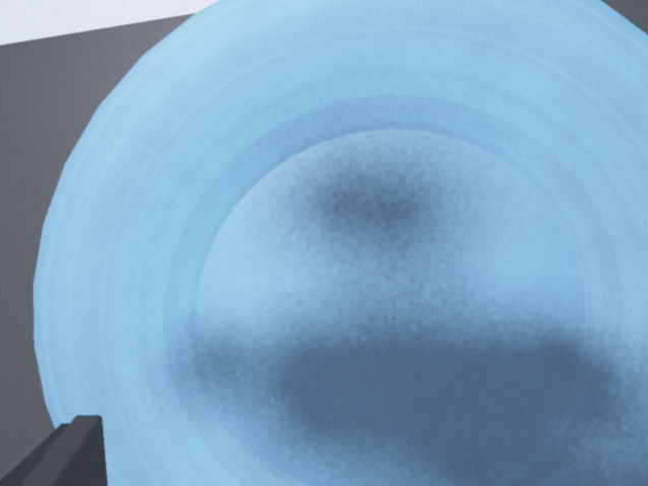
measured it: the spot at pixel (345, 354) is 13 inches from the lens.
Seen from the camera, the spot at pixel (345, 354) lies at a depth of 13 inches.
